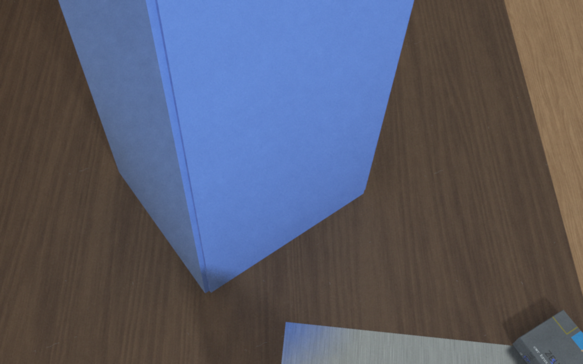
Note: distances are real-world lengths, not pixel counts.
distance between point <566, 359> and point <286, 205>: 0.376 m.
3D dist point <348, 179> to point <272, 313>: 0.194 m.
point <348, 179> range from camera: 0.832 m.
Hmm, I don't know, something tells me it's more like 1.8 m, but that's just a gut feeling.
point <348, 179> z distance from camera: 0.832 m.
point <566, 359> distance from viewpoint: 0.764 m.
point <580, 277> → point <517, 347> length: 1.158 m.
